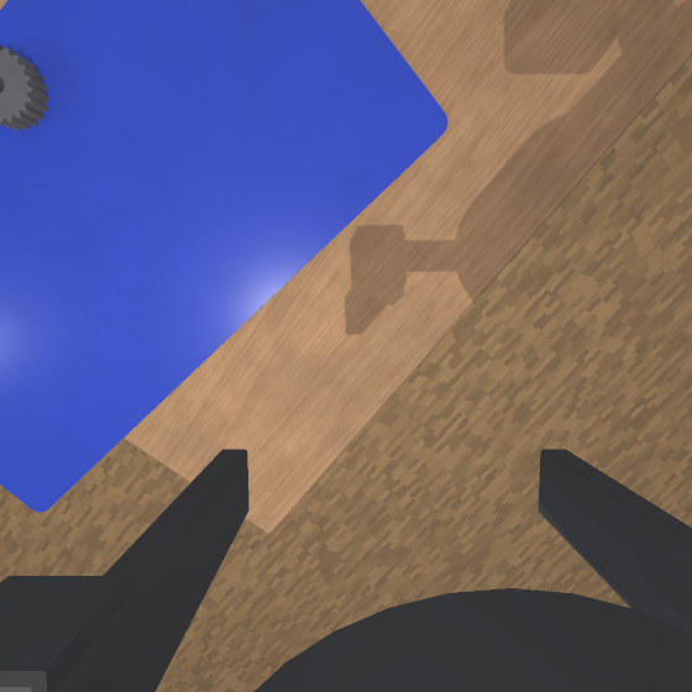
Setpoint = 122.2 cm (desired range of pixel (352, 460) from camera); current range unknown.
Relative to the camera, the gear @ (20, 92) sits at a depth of 25.8 cm.
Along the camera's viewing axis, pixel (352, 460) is 107.1 cm out.
